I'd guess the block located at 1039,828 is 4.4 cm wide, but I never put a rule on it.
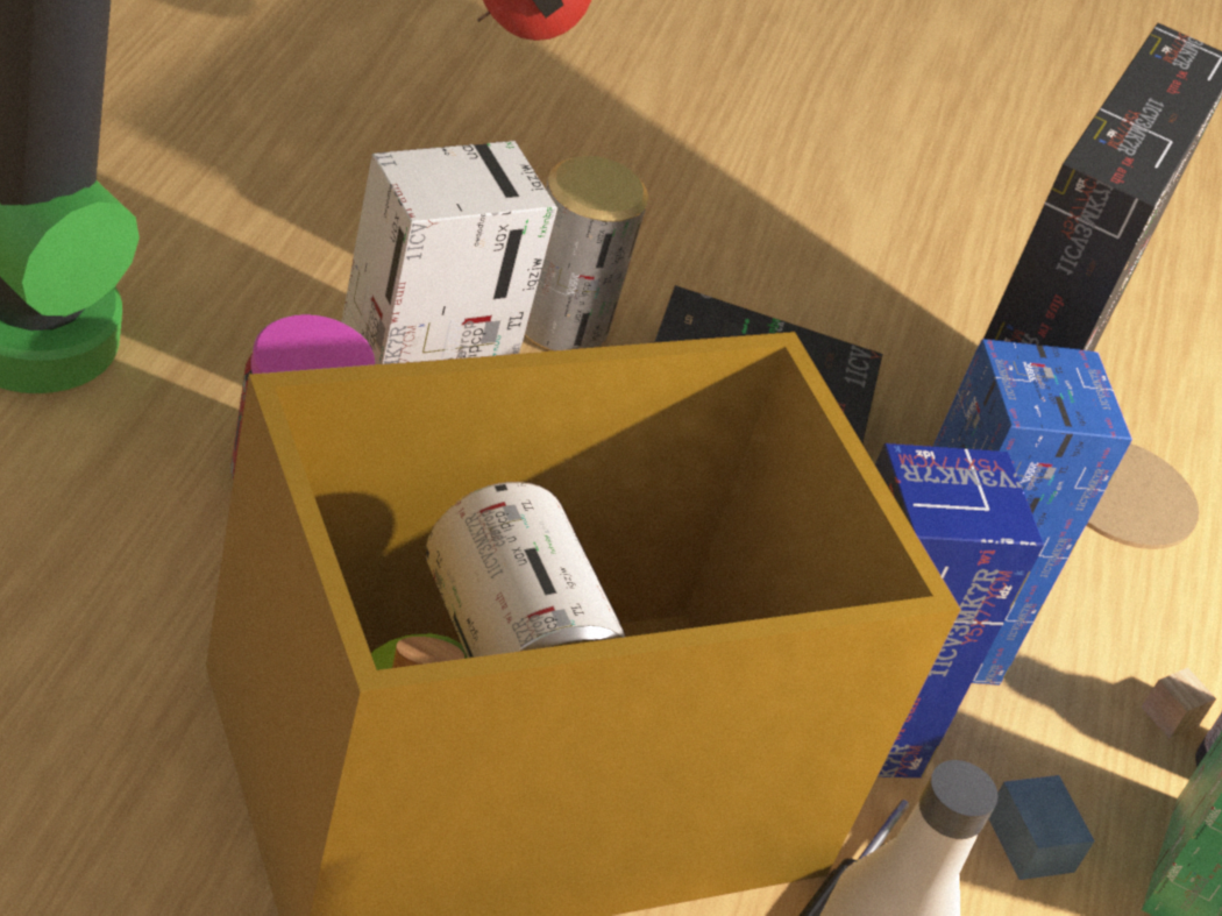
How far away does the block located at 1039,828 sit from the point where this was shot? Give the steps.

True size: about 4.7 cm
Endpoints: (1002, 845), (1077, 808)
Size in pixels = sqrt((1077 - 1002)^2 + (845 - 808)^2) = 84 px
Focal length: about 2150 px
Depth = focal length * true size / size in pixels = 2150 * 4.7 / 84 = 120.3 cm
